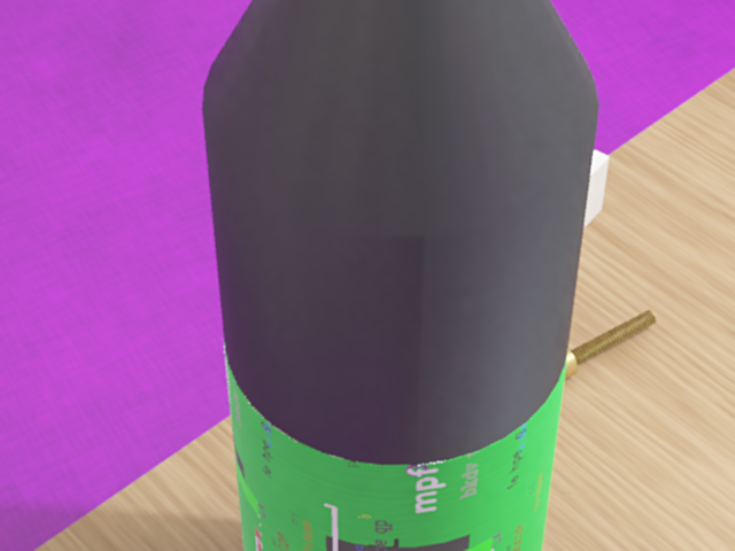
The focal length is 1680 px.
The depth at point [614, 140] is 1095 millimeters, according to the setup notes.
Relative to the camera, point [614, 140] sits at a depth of 1095 millimeters.
